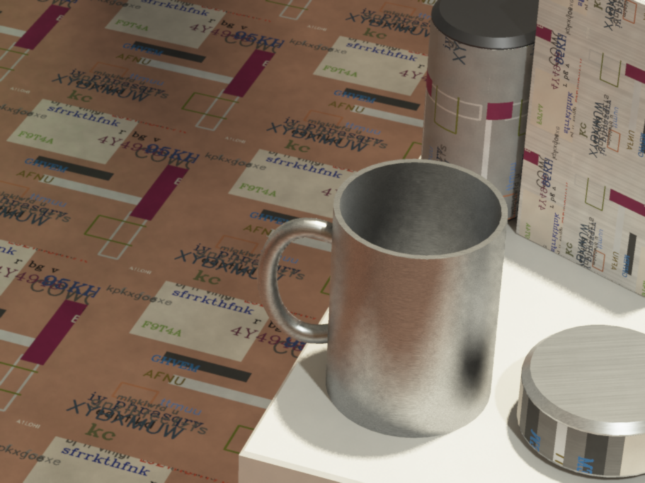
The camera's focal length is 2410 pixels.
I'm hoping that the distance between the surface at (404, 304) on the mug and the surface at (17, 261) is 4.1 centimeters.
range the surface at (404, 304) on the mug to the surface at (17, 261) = 157.6 centimeters
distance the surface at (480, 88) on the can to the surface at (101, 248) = 145.5 centimeters
